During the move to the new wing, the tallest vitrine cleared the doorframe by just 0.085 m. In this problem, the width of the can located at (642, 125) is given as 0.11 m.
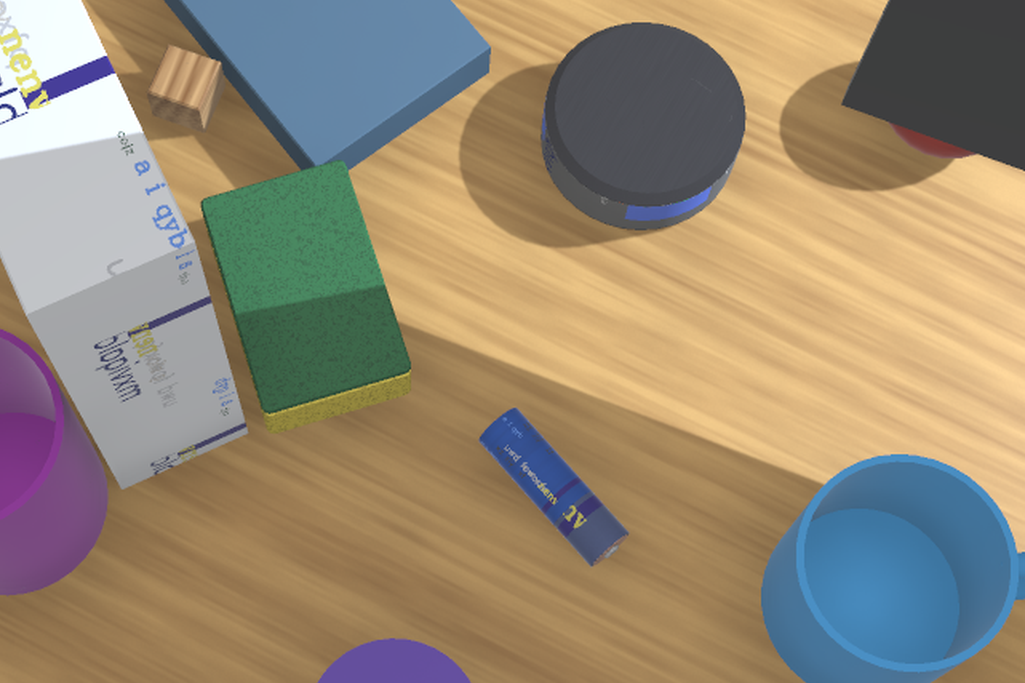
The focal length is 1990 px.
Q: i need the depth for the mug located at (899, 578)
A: roughly 1.075 m
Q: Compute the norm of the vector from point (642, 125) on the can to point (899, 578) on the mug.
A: roughly 0.285 m
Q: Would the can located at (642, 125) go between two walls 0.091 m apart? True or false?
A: false
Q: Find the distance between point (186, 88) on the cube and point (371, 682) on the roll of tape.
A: roughly 0.353 m
